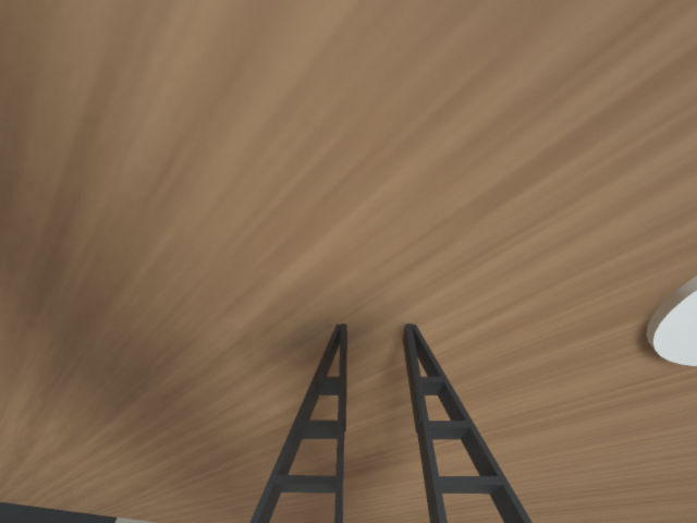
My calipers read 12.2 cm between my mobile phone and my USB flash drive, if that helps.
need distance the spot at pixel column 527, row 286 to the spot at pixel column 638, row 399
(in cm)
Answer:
13.5 cm
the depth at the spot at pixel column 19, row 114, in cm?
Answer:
Looks like 7.6 cm.
